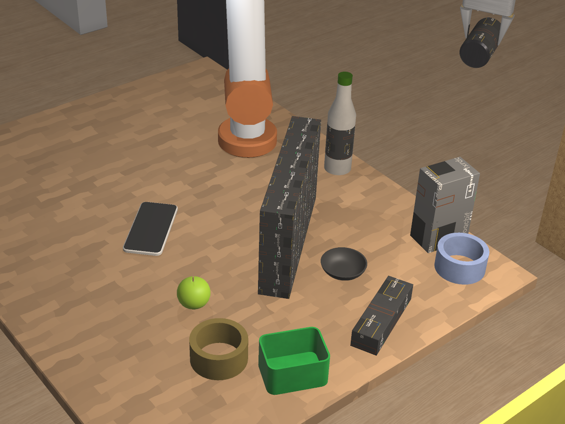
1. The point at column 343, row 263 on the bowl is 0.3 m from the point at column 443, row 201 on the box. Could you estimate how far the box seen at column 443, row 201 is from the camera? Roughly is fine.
2.4 m
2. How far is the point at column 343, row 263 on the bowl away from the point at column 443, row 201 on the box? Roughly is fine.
0.3 m
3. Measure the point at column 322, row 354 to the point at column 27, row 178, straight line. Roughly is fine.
1.1 m
